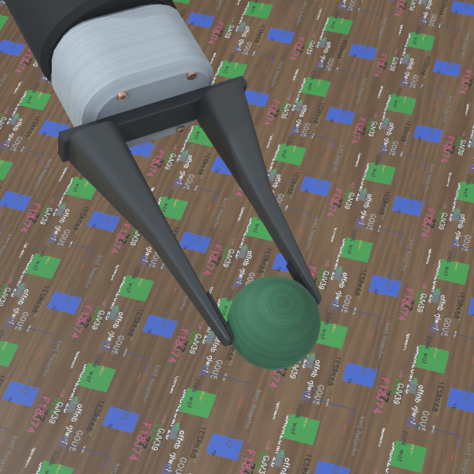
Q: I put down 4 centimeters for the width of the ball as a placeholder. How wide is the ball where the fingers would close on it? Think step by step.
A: Depth ≈ 42.6 cm
Edge pixels: (227, 322), (319, 322)
Apparent size = 319 - 227 = 92 px
Focal length ≈ 1020 px
Physical size = depth · apparent size / focal length = 42.6 · 92 / 1020 = 3.8 cm
